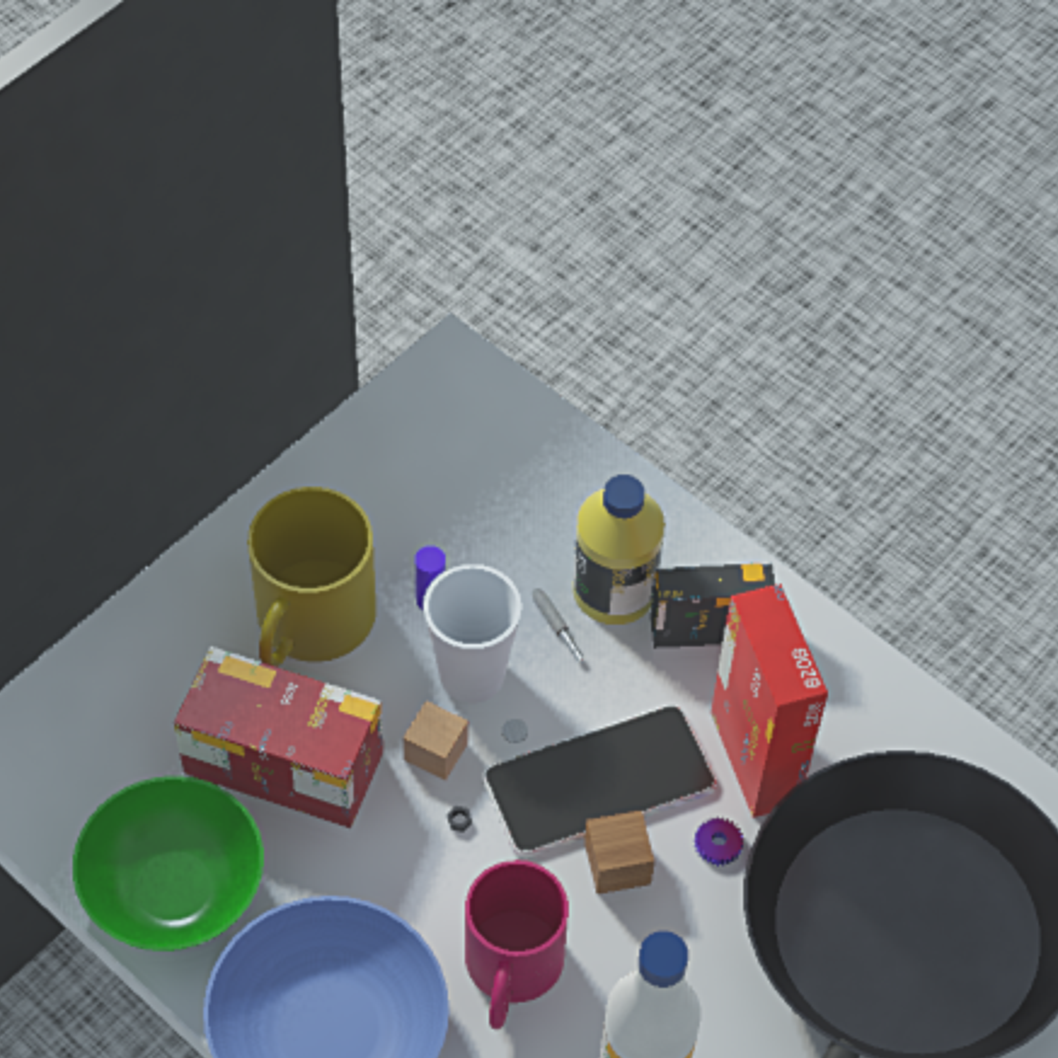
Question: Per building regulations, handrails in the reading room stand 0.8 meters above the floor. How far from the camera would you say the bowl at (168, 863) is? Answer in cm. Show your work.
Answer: Actual size ≈ 13.2 cm
Edge pixels: (73, 863), (262, 863)
Size in pixels = 262 − 73 = 189 px
Focal length ≈ 2520 px
Depth = focal length × actual size ÷ size in pixels = 2520 × 13.2 ÷ 189 = 176.0 cm
